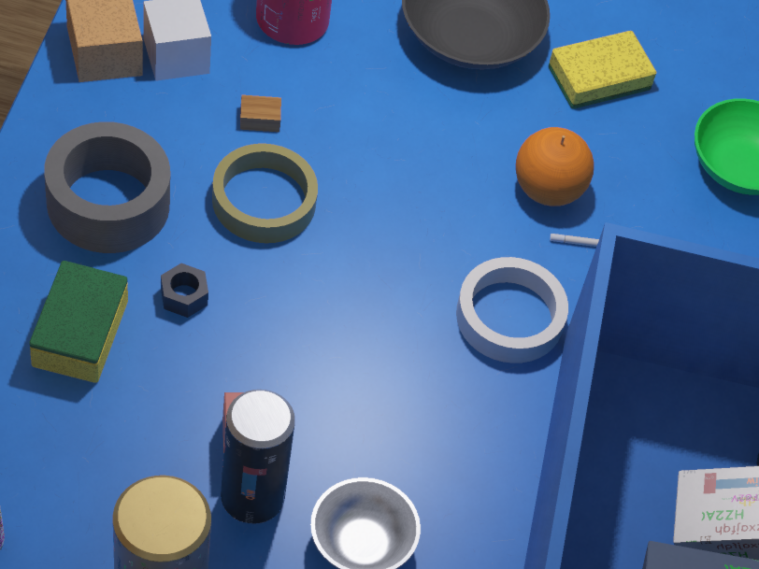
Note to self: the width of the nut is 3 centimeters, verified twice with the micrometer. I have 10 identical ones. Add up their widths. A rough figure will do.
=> 30 centimeters
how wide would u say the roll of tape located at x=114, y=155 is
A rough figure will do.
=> 8 centimeters
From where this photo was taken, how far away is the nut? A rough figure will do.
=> 125 centimeters
